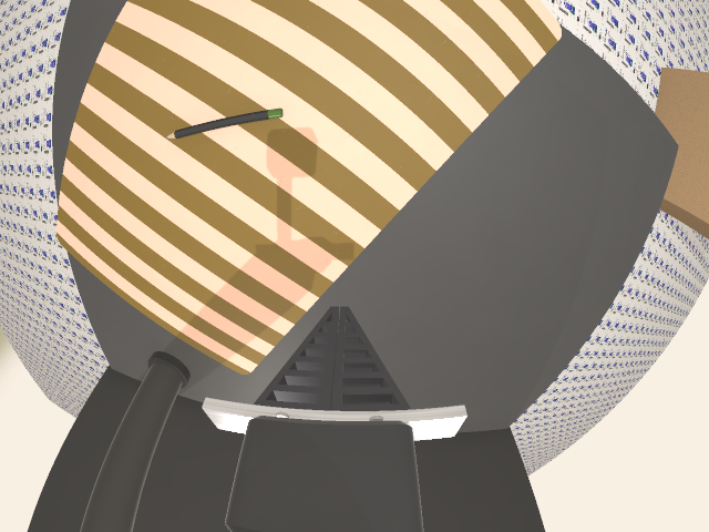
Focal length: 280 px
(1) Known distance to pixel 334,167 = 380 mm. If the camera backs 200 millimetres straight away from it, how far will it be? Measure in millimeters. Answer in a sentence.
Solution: It works out to 580 millimetres.
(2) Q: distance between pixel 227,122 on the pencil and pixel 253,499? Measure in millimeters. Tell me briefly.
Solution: 405 millimetres
